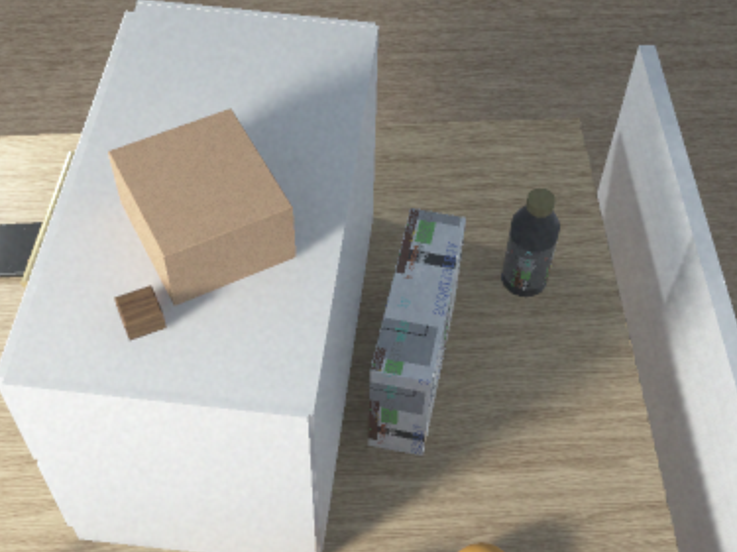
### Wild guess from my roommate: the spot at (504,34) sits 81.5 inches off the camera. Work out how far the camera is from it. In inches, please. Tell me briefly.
The scene depth at the spot at (504,34) is 105 inches.

